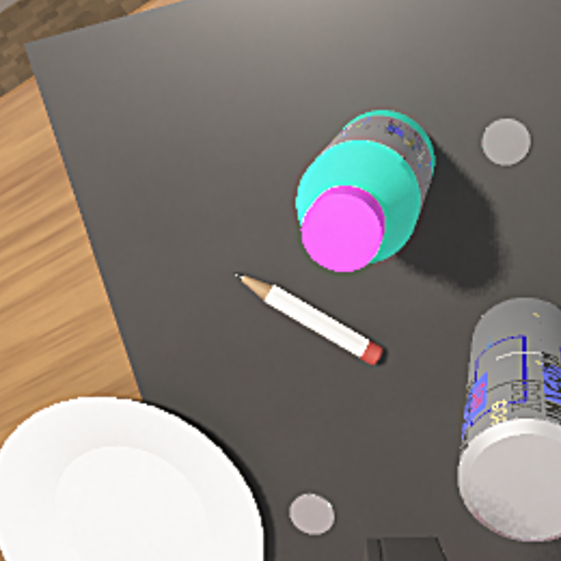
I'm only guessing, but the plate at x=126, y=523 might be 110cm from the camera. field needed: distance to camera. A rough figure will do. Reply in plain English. It's roughly 57cm from the lens.
